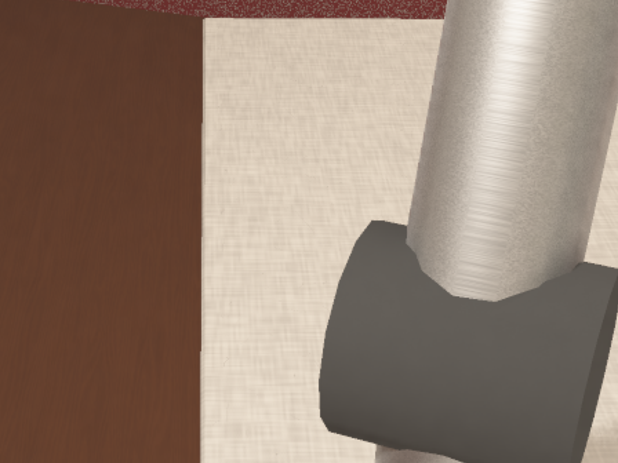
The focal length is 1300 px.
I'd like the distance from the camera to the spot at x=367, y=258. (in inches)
14.6 inches.

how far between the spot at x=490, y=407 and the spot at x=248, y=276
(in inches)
14.9 inches.

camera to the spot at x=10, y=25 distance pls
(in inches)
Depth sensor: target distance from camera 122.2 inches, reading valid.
122.2 inches.

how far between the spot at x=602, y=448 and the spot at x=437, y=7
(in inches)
98.7 inches.

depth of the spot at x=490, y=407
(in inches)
13.9 inches.

